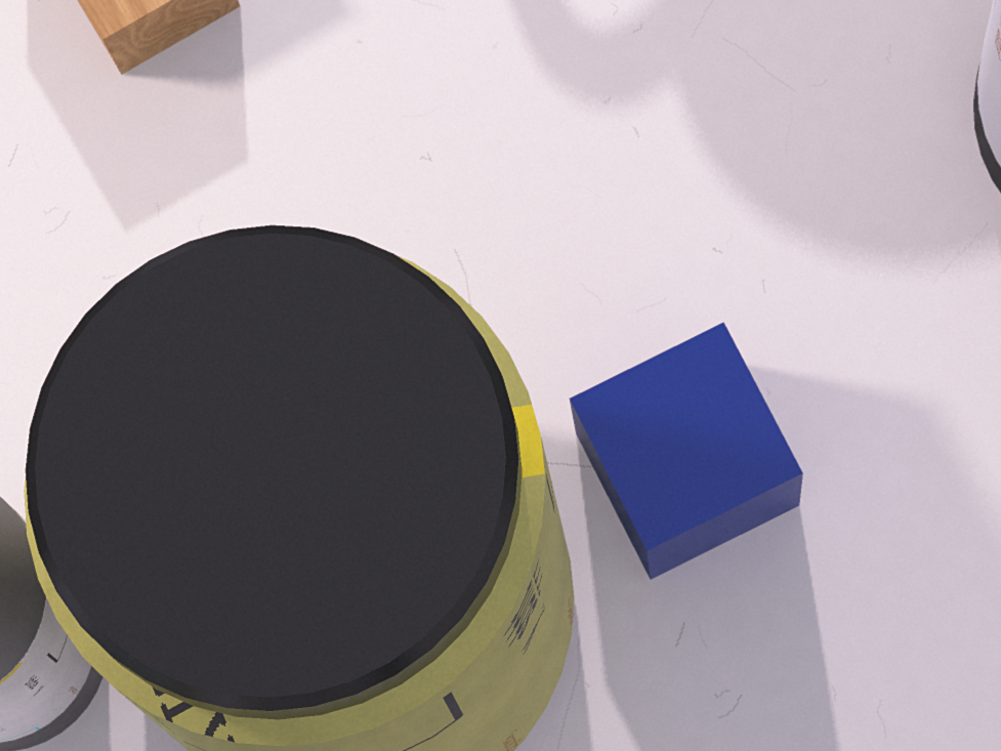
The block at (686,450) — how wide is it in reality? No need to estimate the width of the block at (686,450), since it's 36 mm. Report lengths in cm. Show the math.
Real size = 3.6 cm, as given
So the width is 3.6 cm.
